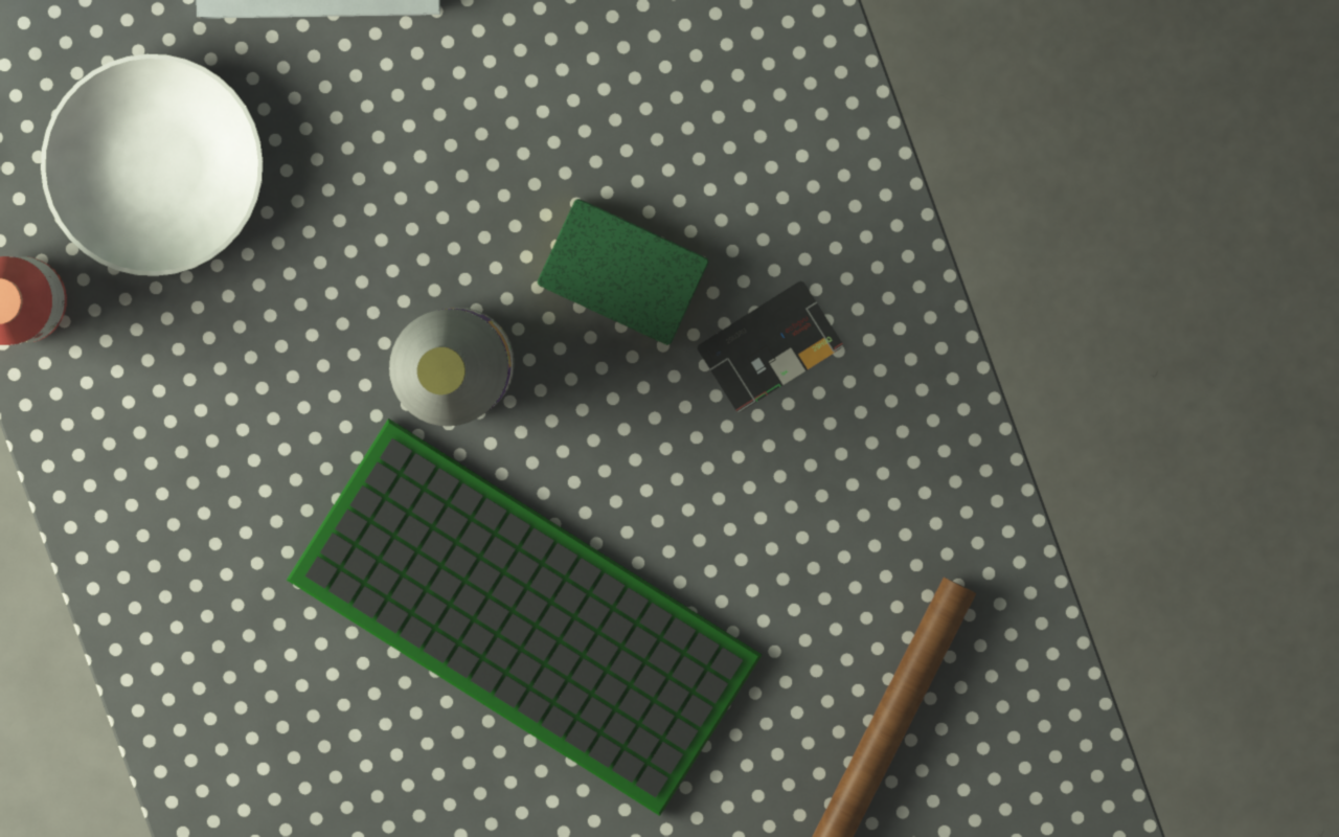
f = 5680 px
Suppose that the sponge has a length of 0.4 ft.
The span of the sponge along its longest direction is 0.4 ft.
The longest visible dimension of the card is 0.3 ft.
